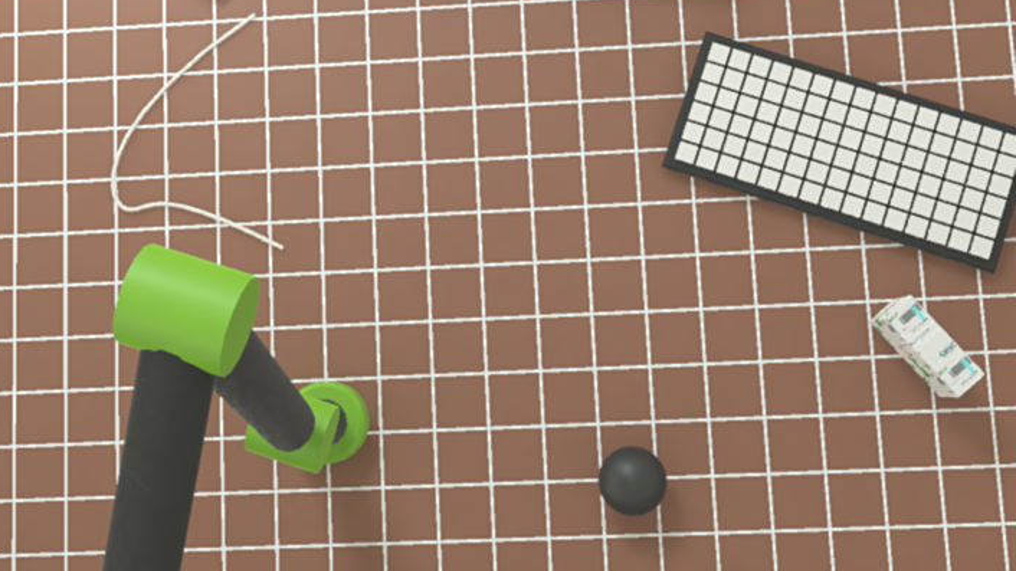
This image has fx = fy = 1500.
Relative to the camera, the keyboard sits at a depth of 1.32 m.
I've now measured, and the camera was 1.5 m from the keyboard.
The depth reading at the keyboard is 1.5 m.
